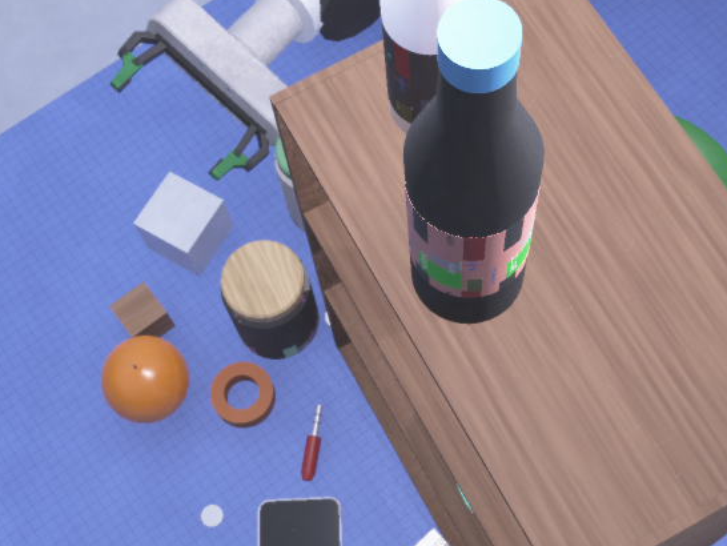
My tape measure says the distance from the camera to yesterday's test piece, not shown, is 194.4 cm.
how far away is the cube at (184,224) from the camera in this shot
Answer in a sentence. The cube at (184,224) sits about 110.6 cm away.
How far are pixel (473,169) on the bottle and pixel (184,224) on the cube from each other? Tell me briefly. Approximately 65.6 cm.
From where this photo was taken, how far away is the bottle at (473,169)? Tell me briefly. Approximately 48.4 cm.
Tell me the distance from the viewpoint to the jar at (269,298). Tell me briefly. Looks like 101.6 cm.
